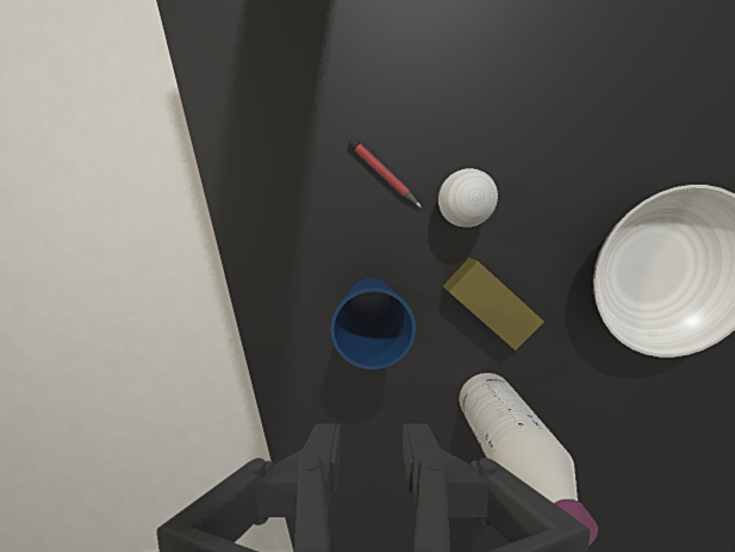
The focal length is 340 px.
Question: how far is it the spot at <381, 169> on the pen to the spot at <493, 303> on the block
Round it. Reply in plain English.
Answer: The vector from the spot at <381, 169> on the pen to the spot at <493, 303> on the block has a length of 0.18 metres.

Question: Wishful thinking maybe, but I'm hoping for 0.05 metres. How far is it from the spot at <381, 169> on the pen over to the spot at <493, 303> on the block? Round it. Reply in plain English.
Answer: The segment joining the spot at <381, 169> on the pen and the spot at <493, 303> on the block has a length of 0.18 metres.

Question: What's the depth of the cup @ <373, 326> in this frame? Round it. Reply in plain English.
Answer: The z-distance from the camera to the cup @ <373, 326> is 0.37 metres.

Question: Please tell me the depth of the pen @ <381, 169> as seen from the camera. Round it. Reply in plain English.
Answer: In camera coordinates, the pen @ <381, 169> has a depth of 0.35 metres.

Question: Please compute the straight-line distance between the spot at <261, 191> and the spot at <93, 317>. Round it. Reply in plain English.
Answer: The segment joining the spot at <261, 191> and the spot at <93, 317> has a length of 1.3 metres.

